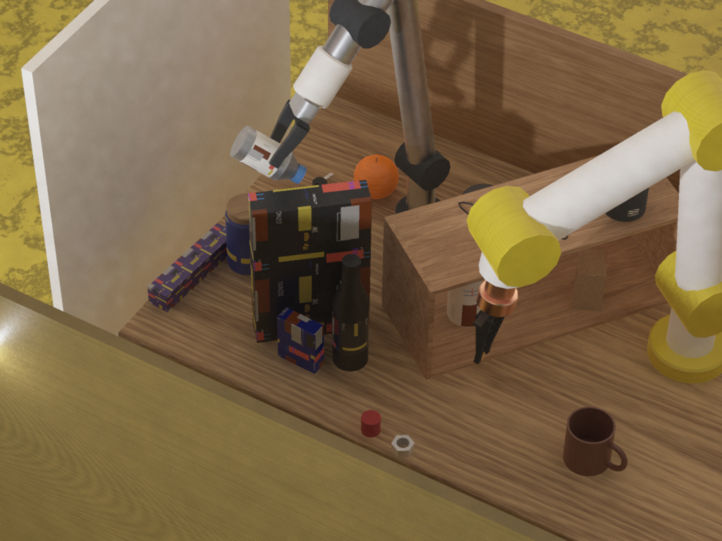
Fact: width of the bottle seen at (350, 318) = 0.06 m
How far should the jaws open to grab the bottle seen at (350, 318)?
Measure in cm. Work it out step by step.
Physical size ~ 6.0 cm (your figure)
So the width is 6.0 cm.
